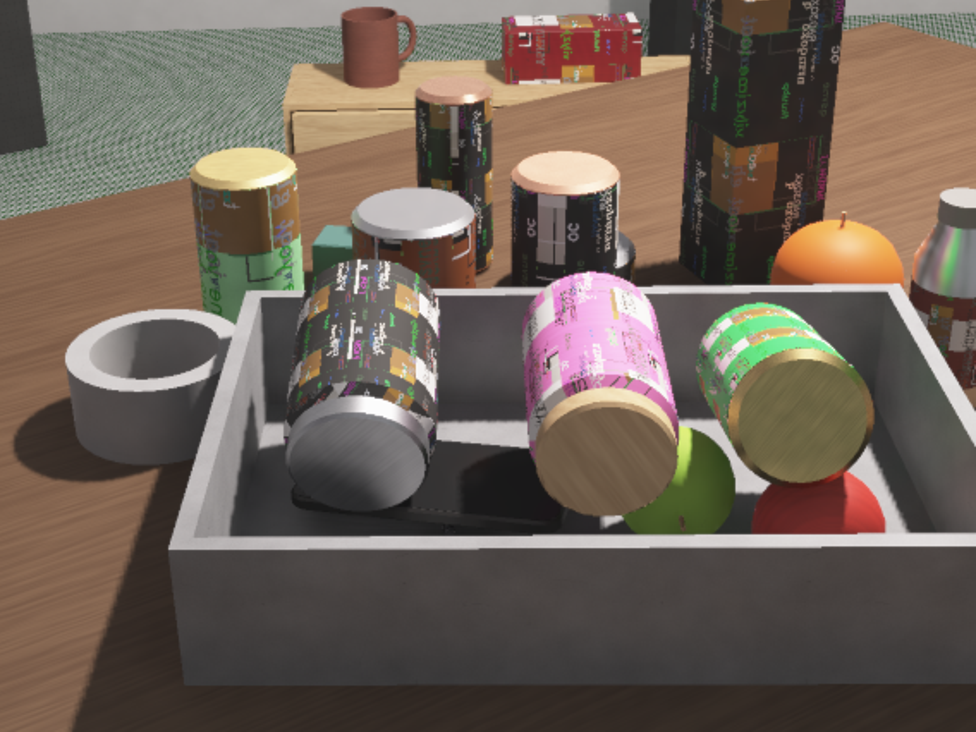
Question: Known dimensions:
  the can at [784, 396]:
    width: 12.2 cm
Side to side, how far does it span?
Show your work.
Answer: Real size ≈ 12.2 cm (given)
There's nothing to calculate: the width is 12.2 cm.
